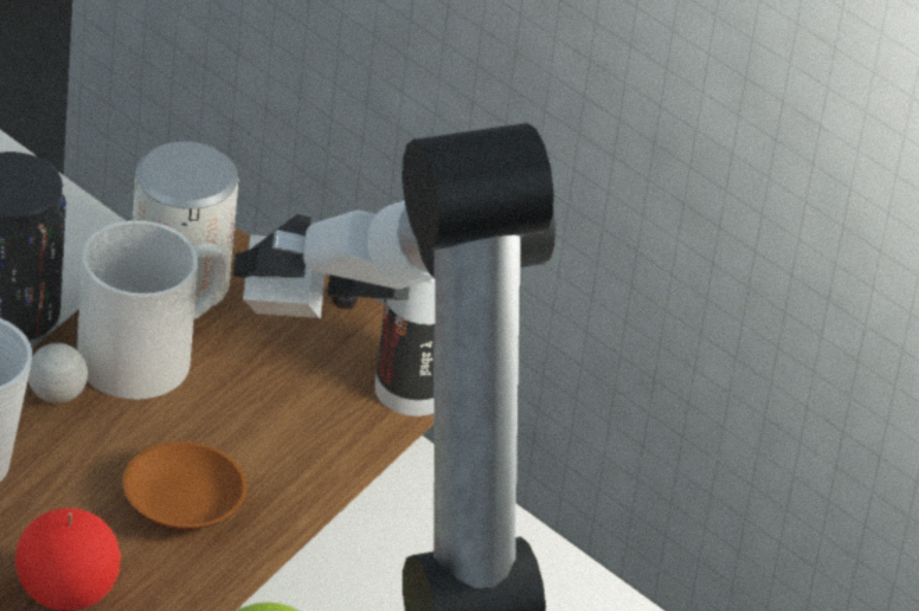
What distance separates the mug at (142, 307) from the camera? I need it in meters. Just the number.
3.37

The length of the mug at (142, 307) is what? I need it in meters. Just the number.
0.13

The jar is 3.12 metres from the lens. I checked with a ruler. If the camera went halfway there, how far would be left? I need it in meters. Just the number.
1.56

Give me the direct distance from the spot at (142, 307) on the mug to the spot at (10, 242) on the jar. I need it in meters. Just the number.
0.1

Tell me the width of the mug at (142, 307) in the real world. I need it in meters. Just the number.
0.08

